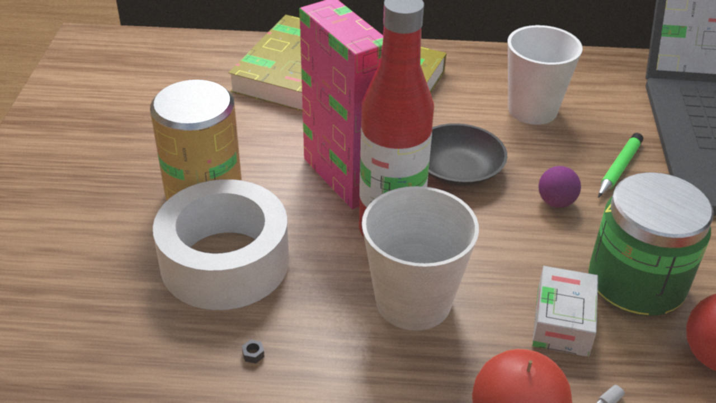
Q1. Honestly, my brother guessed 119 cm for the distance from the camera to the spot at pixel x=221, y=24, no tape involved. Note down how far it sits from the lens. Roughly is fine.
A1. 132 cm

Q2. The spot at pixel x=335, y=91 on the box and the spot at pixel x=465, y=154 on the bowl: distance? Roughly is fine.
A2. 18 cm

